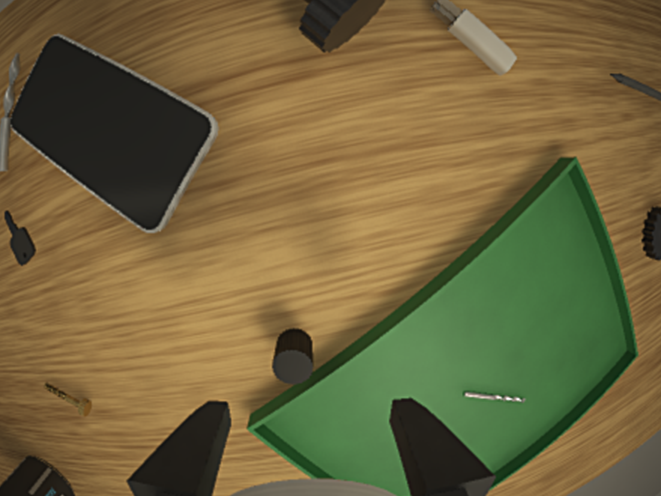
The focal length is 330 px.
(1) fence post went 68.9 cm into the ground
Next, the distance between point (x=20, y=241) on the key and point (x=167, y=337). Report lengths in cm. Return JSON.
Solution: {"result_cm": 13.4}
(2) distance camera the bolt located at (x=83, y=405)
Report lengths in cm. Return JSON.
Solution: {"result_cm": 18.1}
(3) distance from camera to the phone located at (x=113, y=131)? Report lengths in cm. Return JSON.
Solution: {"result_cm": 15.1}
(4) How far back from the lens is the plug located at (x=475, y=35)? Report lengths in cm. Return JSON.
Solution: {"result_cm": 14.9}
